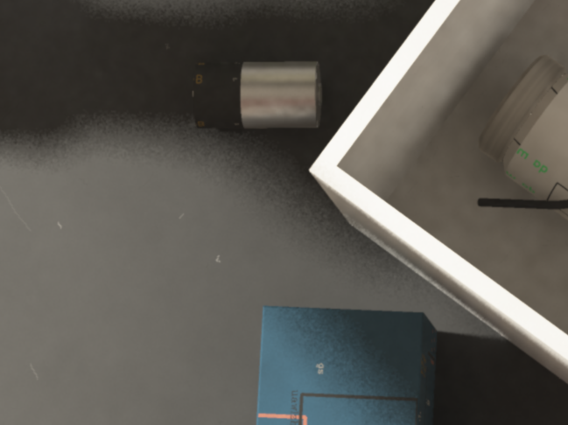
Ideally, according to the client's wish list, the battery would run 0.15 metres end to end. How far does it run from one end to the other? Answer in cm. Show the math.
Distance from the camera: about 146.0 cm
Endpoints: (193, 95), (321, 94)
Apparent size = sqrt((321 - 193)^2 + (95 - 94)^2) = 128 px
Focal length: about 2950 px
Physical size = distance from the camera * apparent size / focal length = 146.0 * 128 / 2950 = 6.3 cm
